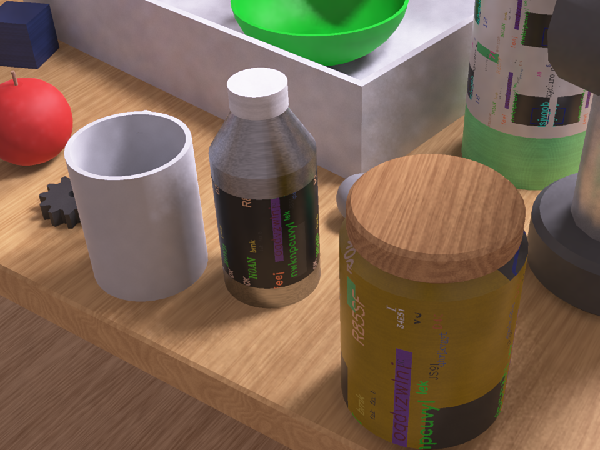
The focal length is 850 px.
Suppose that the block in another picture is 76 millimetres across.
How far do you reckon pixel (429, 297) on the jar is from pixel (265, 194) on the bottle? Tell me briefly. About 125 millimetres, straight-line.
